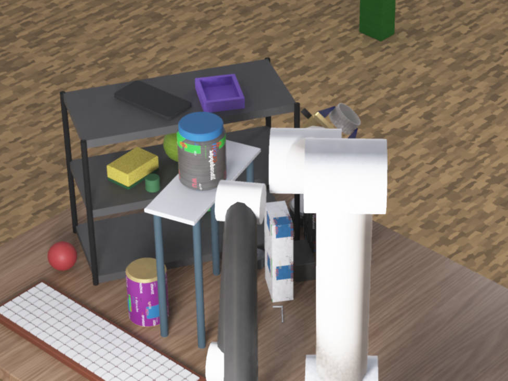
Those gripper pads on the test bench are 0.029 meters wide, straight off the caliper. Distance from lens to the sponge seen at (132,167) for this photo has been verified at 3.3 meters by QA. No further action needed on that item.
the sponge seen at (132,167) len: 0.1 meters.
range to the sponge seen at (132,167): 3.3 meters.
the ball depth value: 3.3 meters.
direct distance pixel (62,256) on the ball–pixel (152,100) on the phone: 0.4 meters.
